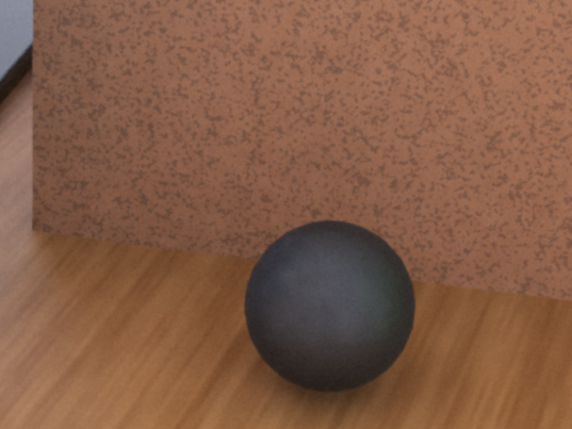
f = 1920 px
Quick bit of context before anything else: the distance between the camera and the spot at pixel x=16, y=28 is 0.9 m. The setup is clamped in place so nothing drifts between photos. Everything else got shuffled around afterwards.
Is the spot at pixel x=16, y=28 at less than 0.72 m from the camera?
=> No
